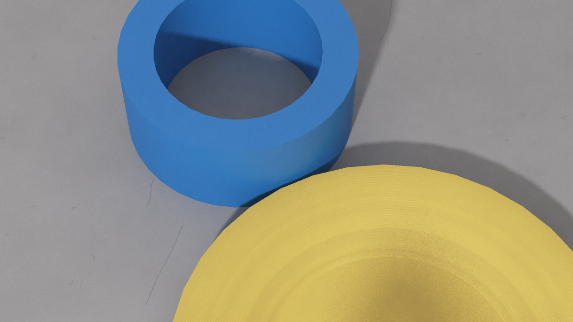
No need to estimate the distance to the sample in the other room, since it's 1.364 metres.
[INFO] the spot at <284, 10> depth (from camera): 0.568 metres
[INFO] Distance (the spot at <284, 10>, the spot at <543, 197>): 0.149 metres
